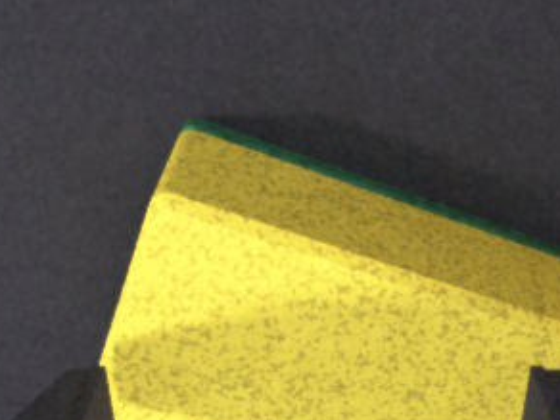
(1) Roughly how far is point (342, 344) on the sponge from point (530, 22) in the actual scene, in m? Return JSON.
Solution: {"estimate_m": 0.074}
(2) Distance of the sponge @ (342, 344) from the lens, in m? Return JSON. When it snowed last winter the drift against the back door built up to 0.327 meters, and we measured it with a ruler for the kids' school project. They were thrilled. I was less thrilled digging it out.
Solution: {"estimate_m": 0.131}
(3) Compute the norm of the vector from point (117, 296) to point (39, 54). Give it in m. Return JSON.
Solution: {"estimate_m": 0.057}
